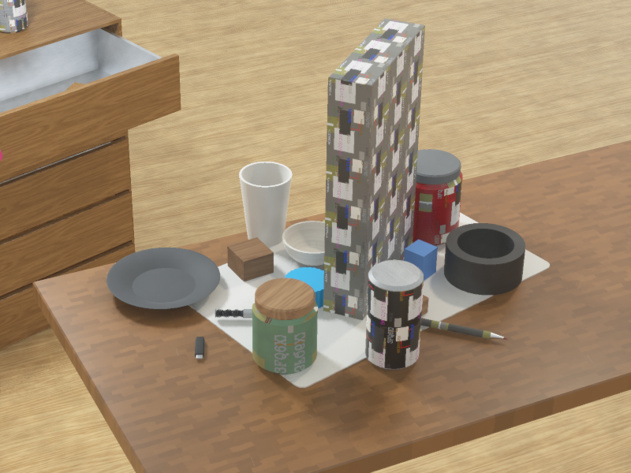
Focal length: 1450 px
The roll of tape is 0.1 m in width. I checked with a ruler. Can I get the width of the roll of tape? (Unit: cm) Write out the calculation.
Actual size = 10.0 cm (given)
No estimate is needed, so the answer is 10.0 cm.
